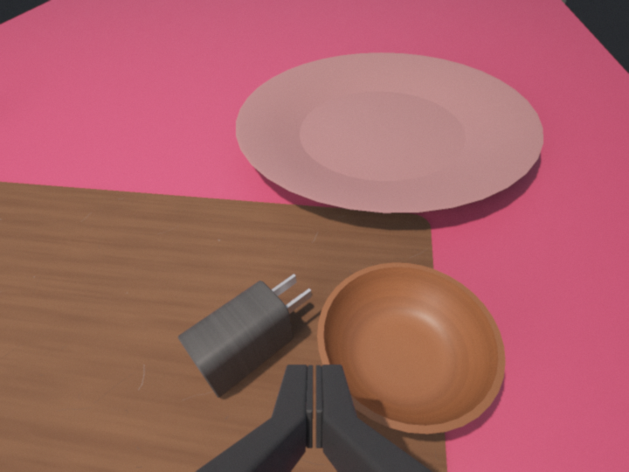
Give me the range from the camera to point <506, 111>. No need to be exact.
32 cm, roughly.
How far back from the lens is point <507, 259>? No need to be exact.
Estimated at 23 cm.
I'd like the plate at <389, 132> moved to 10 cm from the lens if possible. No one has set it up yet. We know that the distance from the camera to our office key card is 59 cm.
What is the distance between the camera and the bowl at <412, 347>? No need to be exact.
19 cm or so.
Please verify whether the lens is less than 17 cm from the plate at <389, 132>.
No
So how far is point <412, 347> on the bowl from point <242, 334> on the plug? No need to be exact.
Roughly 9 cm.
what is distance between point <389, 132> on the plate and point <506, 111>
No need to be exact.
I get 10 cm.
